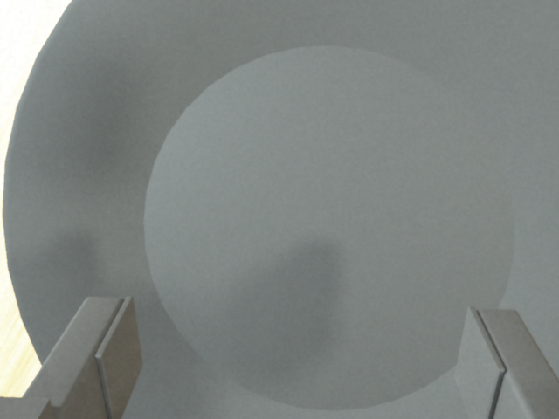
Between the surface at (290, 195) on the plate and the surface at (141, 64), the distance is 76 mm.
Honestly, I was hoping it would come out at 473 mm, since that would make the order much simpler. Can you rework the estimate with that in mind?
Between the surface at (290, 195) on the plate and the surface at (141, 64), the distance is 76 mm.
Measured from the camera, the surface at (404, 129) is 190 mm away.
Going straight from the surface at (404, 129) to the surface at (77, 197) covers 133 mm.
